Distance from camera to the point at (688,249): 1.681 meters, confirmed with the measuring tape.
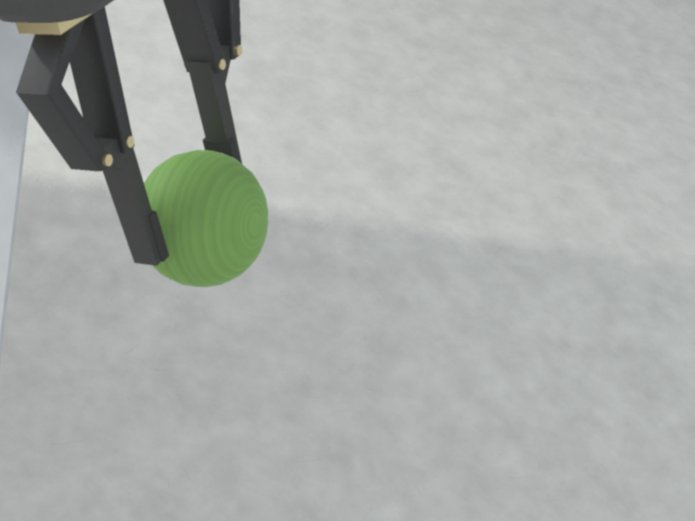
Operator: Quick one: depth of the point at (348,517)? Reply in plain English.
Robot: The depth is 1.15 meters.
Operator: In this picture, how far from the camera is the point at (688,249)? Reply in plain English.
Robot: The stated value is 1.681 meters.
